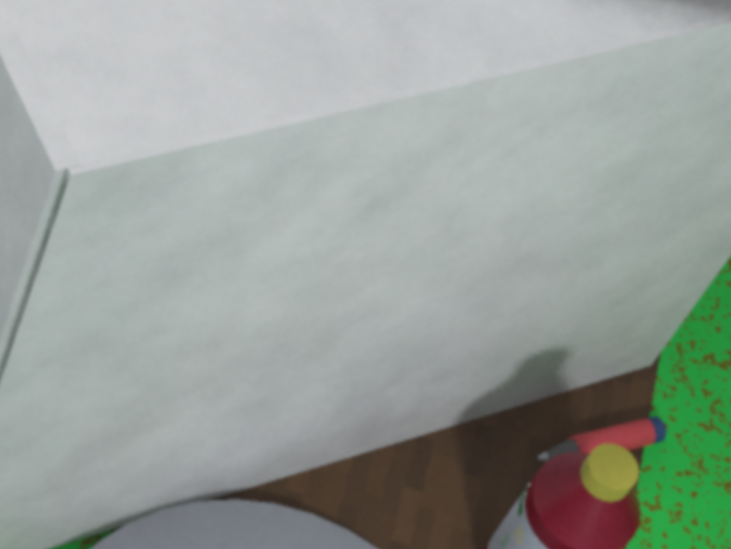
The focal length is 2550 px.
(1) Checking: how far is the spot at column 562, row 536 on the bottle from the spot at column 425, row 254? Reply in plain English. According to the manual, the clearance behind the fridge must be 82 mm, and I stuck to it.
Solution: Straight-line distance, the spot at column 562, row 536 on the bottle to the spot at column 425, row 254: 203 mm.
